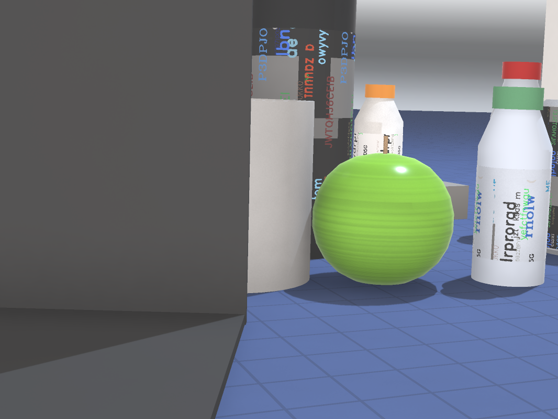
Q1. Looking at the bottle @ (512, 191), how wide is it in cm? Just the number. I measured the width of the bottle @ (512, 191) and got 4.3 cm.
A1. 4.3

